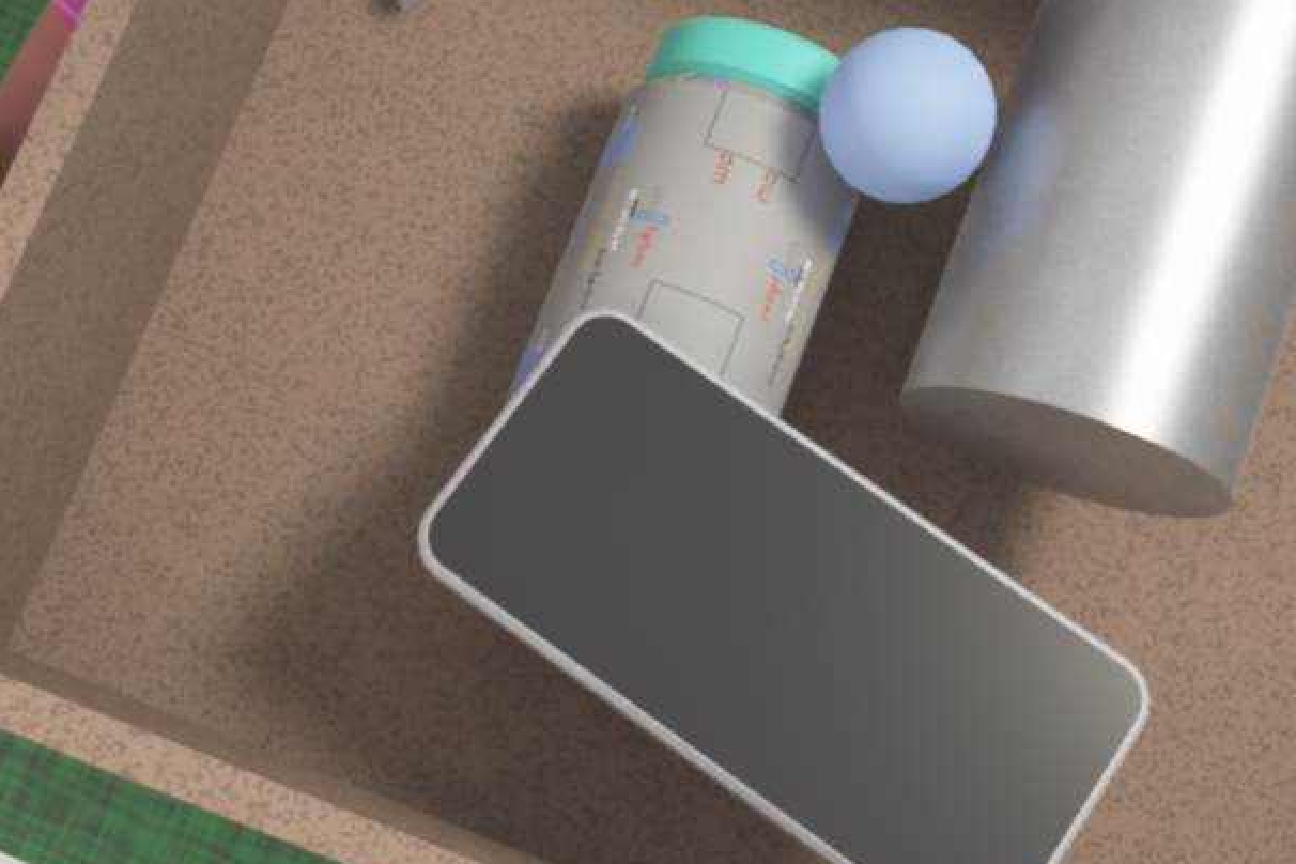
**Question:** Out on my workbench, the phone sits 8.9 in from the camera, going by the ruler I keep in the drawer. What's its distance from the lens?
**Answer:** That's 8.9 in.

